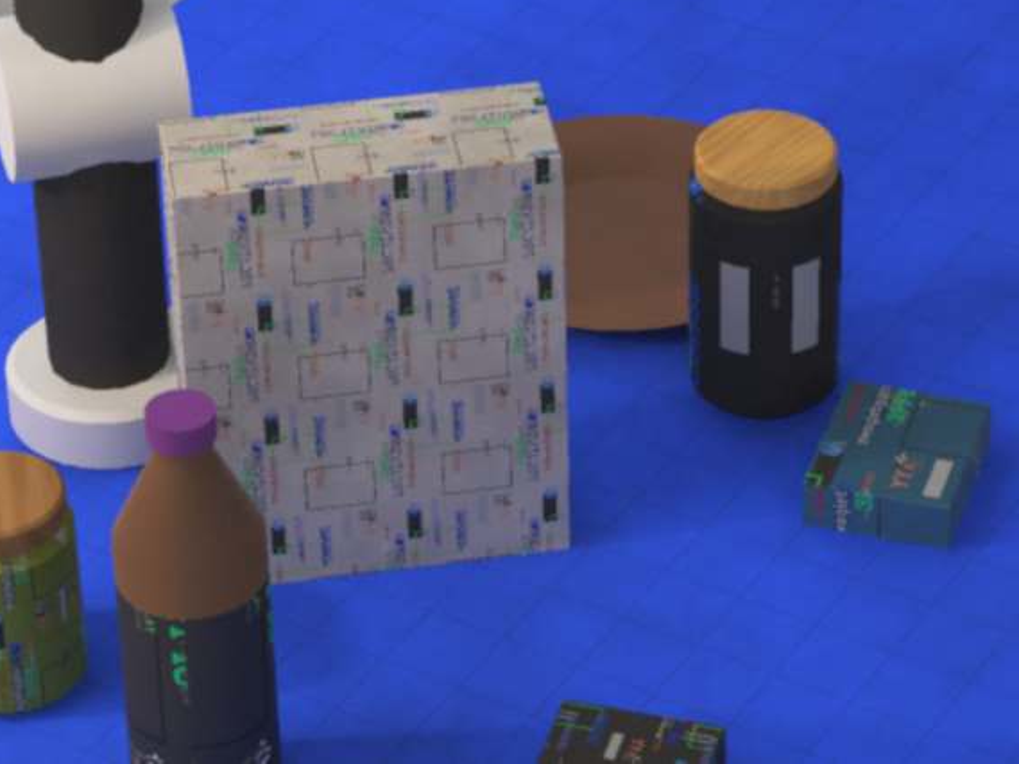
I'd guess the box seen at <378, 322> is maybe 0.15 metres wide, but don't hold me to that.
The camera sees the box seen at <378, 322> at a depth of 2.13 metres.
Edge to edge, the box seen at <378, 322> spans 0.18 metres.
